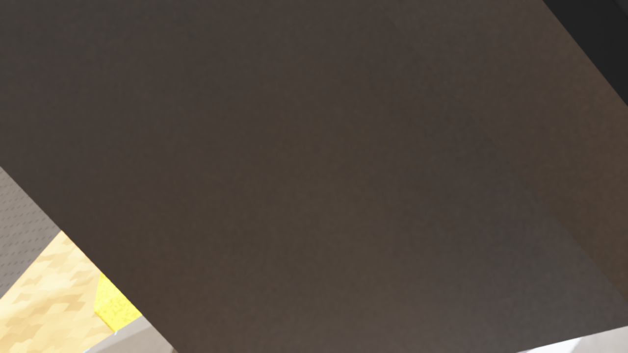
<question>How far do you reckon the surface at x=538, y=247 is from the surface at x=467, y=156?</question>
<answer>0.045 m</answer>
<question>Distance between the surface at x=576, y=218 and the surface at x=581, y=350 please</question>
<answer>0.263 m</answer>
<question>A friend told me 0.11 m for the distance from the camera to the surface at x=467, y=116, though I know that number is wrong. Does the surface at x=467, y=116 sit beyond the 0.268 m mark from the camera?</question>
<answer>yes</answer>
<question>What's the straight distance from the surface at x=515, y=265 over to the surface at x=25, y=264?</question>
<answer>3.746 m</answer>
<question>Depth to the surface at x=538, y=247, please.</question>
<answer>0.694 m</answer>
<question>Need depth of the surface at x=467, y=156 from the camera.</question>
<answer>0.679 m</answer>
